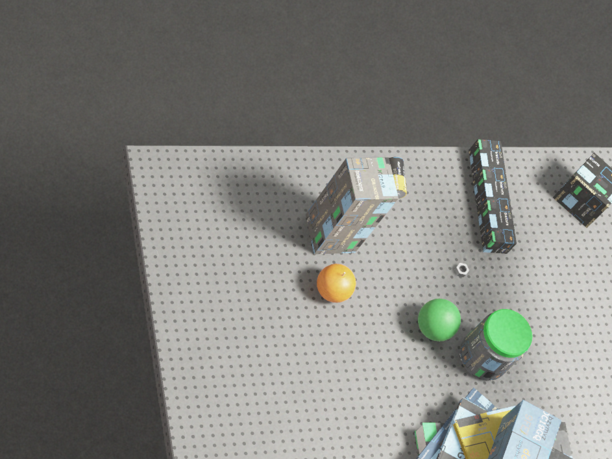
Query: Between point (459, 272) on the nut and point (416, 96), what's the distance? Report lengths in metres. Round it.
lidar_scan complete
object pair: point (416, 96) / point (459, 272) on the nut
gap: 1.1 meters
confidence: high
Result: 1.1
